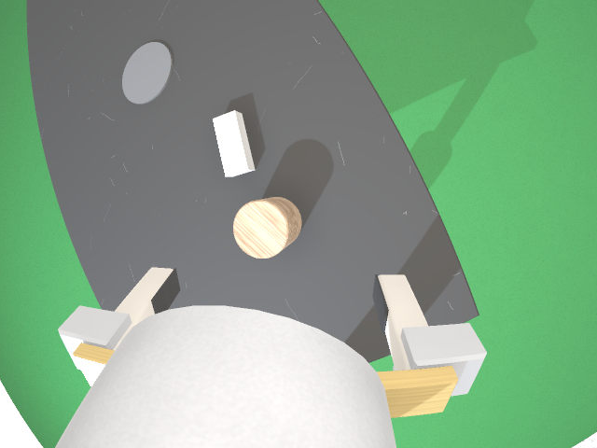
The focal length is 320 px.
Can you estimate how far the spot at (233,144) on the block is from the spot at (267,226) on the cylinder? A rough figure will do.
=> 11 centimeters
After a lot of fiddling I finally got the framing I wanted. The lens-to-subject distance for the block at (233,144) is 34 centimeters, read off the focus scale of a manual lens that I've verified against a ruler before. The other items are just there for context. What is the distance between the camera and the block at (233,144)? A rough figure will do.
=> 34 centimeters
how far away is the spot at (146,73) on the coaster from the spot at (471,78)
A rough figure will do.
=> 106 centimeters
